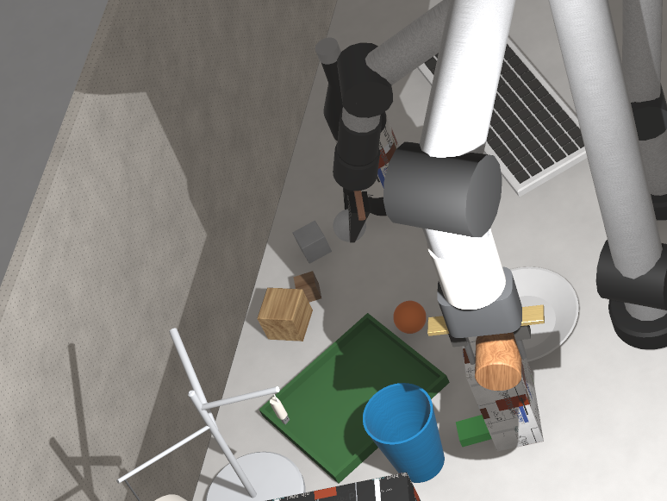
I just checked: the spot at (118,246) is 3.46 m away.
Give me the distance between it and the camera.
3.46 m
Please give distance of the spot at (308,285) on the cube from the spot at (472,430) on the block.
about 0.39 m
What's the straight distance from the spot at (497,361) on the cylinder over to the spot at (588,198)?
about 0.75 m
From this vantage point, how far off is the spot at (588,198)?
about 3.11 m
